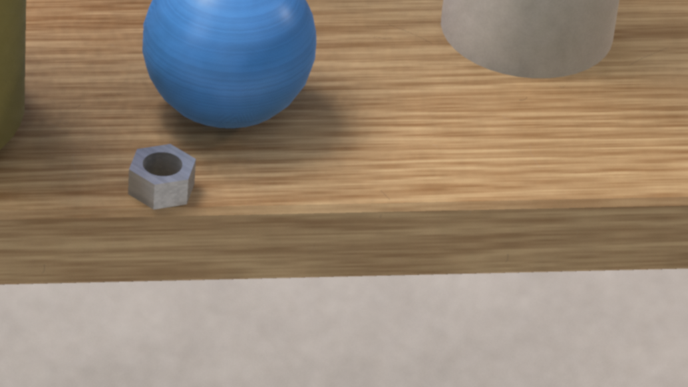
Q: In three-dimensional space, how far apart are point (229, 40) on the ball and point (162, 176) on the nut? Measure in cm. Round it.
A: 5 cm
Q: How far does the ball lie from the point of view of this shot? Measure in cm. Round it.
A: 93 cm
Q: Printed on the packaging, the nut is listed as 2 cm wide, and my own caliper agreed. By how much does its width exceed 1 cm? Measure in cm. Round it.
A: 1 cm
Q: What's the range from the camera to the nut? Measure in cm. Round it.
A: 89 cm
